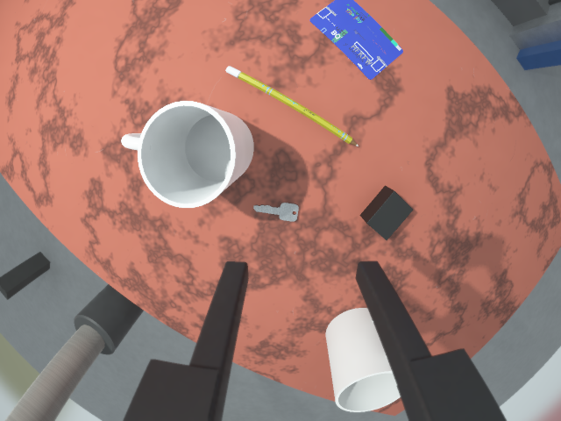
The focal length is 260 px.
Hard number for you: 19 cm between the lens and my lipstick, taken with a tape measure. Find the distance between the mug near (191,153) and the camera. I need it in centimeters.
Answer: 24 cm
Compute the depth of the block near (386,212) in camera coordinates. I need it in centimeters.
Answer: 23 cm
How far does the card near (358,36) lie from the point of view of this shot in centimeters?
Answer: 20 cm
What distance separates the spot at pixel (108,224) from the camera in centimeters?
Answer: 27 cm
